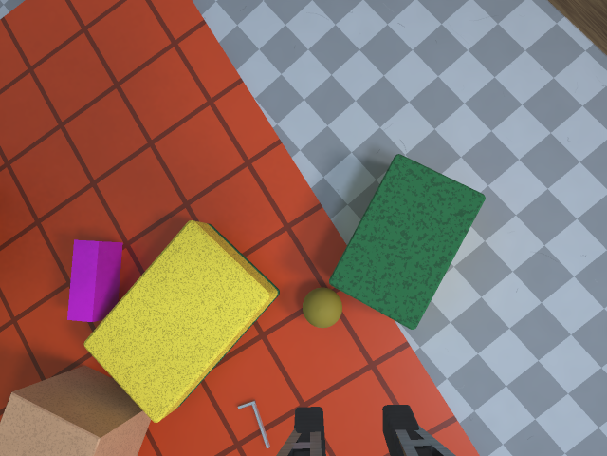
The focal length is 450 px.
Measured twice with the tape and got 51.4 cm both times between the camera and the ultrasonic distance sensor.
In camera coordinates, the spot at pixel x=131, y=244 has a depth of 34 cm.
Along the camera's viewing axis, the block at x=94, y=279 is 31.1 cm out.
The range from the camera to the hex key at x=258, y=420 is 31.3 cm.
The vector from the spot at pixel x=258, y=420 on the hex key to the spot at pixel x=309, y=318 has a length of 8.5 cm.
